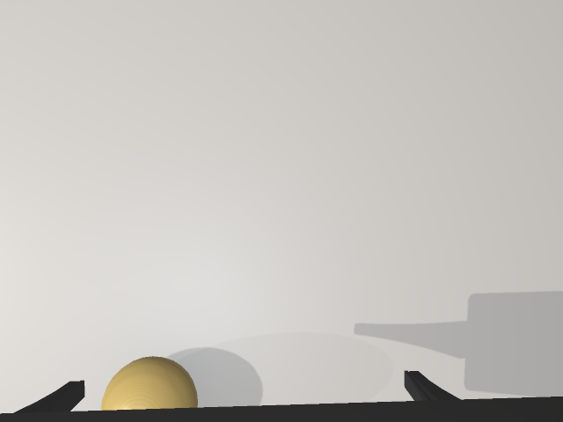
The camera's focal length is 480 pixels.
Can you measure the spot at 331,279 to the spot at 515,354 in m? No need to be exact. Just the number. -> 0.1
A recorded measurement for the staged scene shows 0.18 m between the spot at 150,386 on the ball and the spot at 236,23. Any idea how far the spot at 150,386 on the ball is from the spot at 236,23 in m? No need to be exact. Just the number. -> 0.18
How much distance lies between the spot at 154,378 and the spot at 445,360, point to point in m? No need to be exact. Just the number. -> 0.14
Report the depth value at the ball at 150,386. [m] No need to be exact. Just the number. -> 0.19
